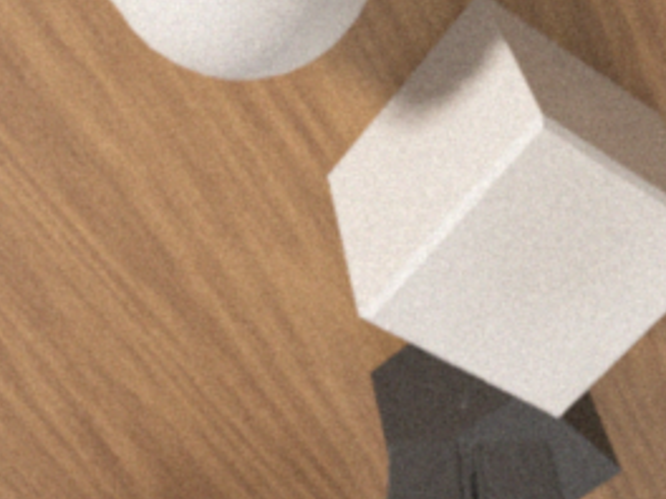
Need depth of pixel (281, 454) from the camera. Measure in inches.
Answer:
8 inches.
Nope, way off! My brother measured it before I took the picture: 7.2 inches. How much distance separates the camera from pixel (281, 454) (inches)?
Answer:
7.2 inches.
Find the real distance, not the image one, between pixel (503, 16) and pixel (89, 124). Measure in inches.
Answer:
1.9 inches.
